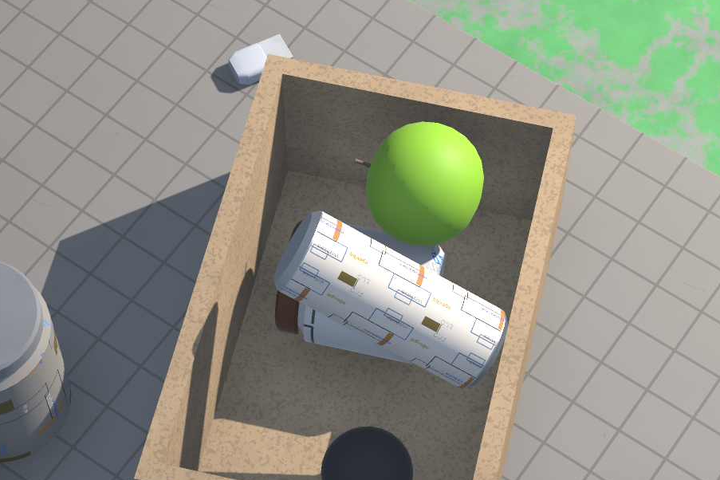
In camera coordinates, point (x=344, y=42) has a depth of 145 cm.
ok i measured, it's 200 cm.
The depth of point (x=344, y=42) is 200 cm.
